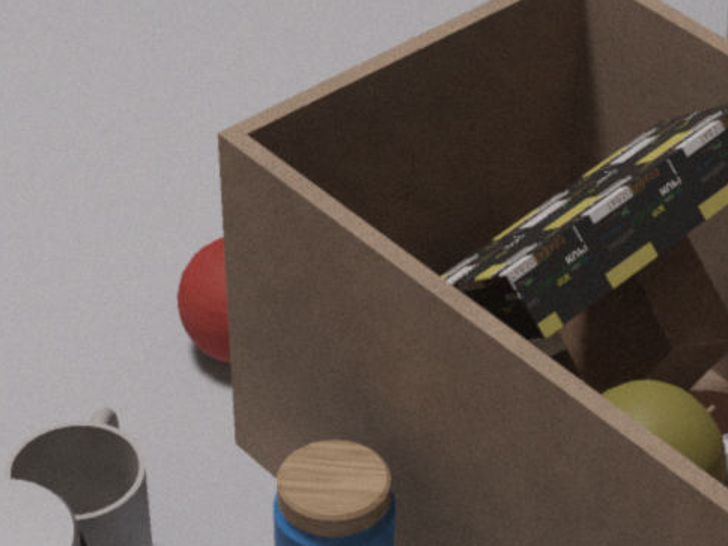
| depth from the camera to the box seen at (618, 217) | 116.3 cm |
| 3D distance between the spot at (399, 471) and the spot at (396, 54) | 22.4 cm |
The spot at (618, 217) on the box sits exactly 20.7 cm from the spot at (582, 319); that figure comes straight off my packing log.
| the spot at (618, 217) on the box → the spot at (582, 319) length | 20.7 cm |
